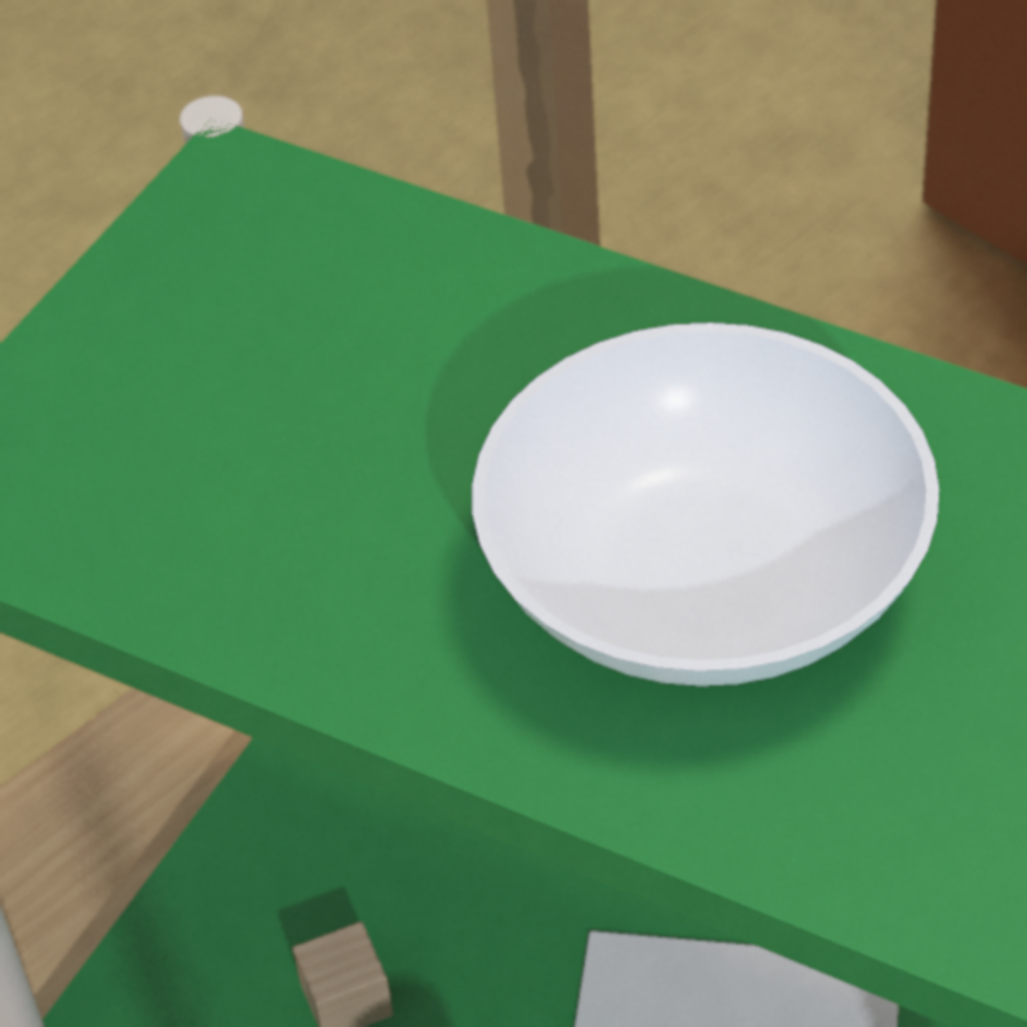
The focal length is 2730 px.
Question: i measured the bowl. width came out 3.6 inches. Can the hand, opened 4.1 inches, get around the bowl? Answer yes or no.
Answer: Yes

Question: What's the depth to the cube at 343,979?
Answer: 28.5 inches

